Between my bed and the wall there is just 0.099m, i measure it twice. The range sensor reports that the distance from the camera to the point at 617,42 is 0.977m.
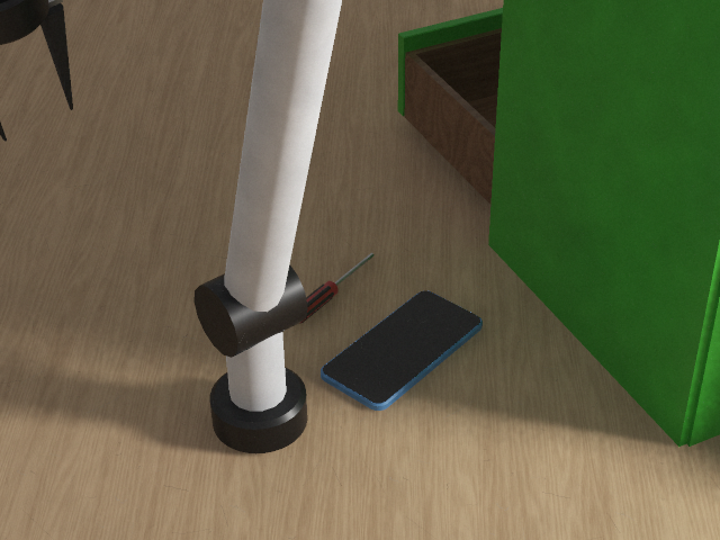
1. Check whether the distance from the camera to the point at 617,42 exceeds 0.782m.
Yes.
